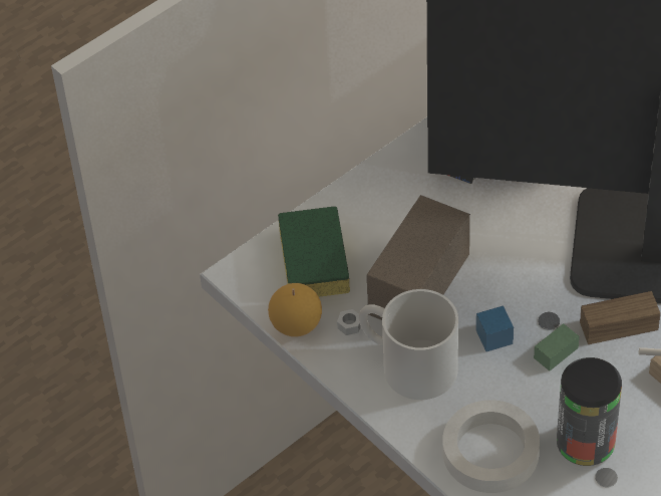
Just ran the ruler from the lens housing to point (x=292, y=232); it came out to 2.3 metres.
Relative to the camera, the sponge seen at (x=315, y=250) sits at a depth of 2.28 metres.
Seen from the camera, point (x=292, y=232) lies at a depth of 2.3 metres.
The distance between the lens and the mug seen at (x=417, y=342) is 2.23 metres.
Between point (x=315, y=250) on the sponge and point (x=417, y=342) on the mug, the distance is 0.15 metres.
